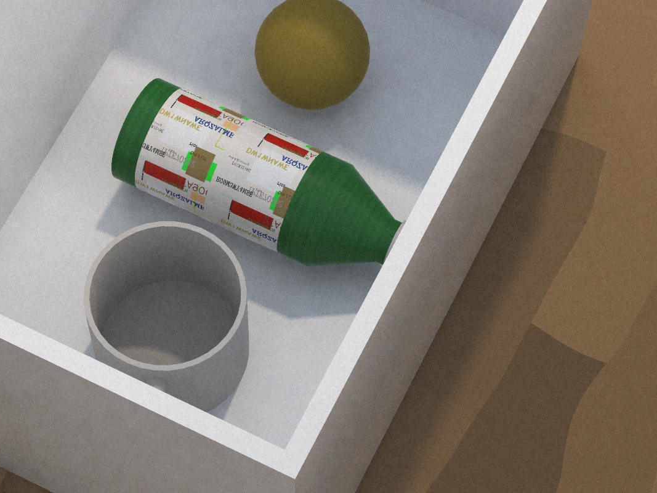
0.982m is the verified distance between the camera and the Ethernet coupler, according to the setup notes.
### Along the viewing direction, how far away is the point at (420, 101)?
~1.258m

